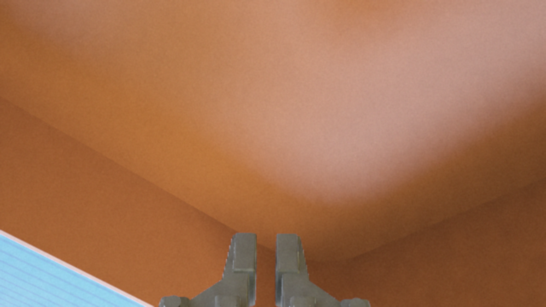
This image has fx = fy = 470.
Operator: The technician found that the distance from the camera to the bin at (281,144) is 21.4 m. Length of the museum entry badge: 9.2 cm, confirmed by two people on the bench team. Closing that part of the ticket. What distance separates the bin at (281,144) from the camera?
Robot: That 21.4 m doesn't fit this picture. I'd estimate 21.4 cm.
